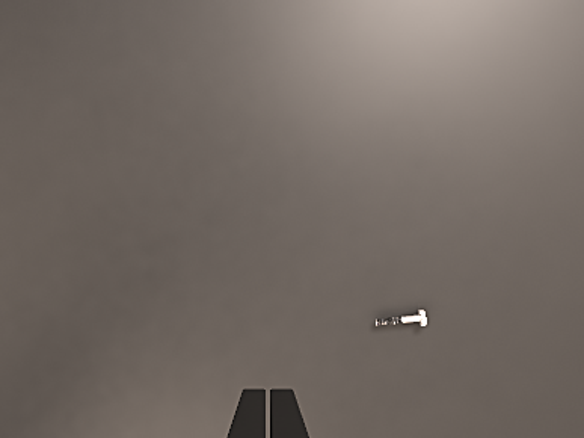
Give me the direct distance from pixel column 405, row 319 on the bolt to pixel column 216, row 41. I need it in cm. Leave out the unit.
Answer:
15.3
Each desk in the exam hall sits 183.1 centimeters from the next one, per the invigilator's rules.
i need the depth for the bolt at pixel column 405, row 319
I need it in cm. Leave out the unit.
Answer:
23.2
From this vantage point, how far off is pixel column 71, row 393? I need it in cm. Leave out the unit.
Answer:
23.9
